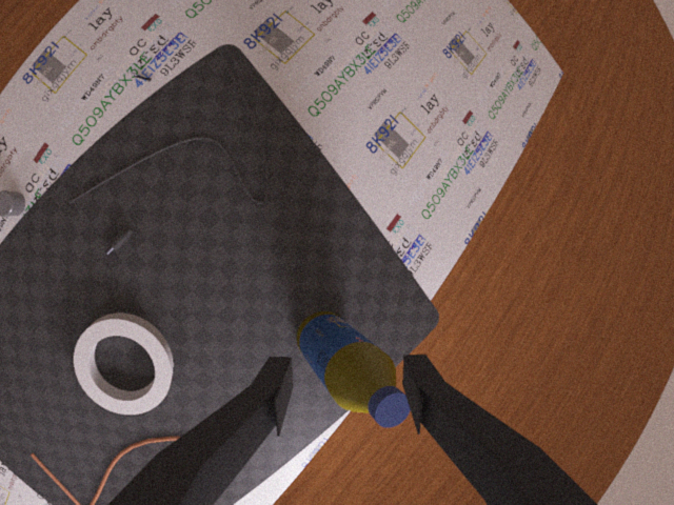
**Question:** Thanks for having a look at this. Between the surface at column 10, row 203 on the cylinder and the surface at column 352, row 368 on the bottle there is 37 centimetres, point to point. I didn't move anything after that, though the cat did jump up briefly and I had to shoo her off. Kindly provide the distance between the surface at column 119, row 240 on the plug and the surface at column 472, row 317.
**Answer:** 156 centimetres.

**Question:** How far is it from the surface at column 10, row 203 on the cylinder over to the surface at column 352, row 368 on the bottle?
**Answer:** 37 centimetres.

